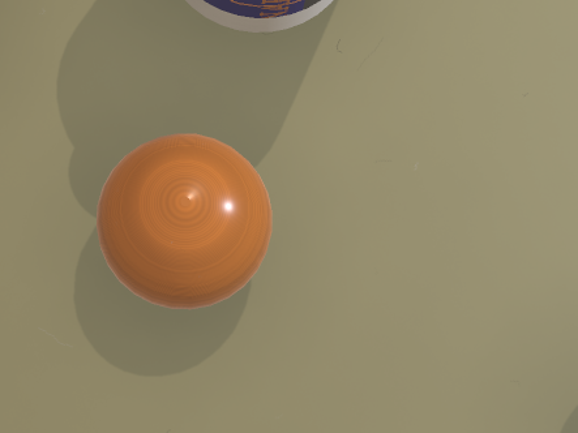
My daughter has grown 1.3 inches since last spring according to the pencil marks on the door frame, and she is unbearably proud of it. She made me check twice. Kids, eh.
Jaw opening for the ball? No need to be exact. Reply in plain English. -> Looks like 2 inches.
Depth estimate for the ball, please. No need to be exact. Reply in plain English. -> Close to 18 inches.
